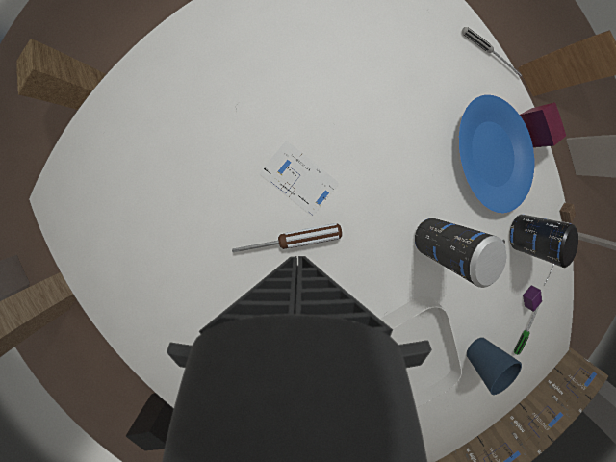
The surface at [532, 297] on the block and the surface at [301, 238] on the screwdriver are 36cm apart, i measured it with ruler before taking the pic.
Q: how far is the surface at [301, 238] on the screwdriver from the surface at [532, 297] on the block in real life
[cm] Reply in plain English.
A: Straight line: 36cm.
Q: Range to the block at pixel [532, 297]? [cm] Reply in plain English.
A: 24.6cm.
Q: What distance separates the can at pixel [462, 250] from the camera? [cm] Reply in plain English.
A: Depth: 15.7cm.
